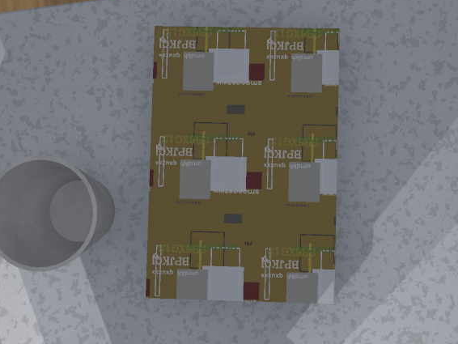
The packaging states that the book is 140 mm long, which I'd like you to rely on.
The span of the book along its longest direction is 140 mm.
